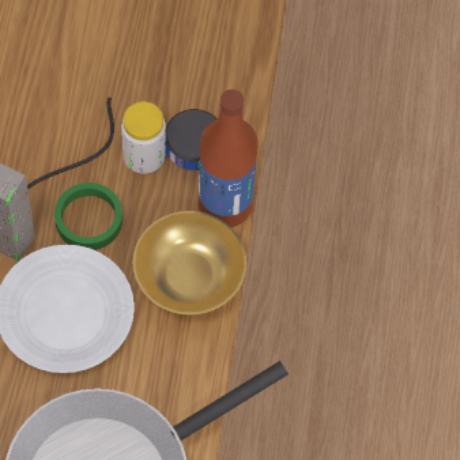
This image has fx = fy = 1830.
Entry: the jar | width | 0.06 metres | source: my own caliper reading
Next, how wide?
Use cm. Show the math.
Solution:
Physical span = 6.0 cm (your figure)
There's nothing to calculate: the width is 6.0 cm.
